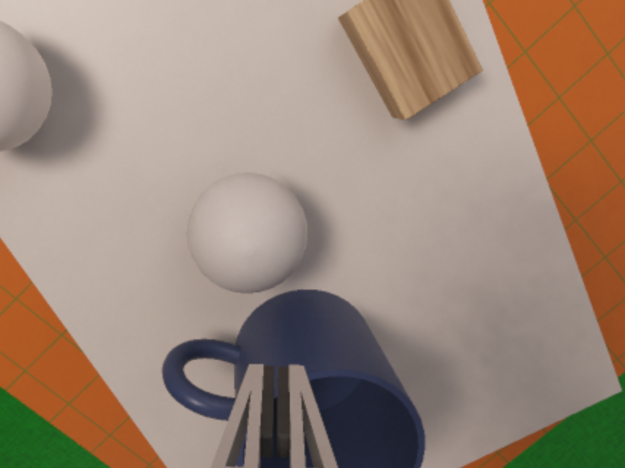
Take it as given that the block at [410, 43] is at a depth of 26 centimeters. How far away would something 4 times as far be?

104 centimeters

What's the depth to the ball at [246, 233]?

23.4 centimeters

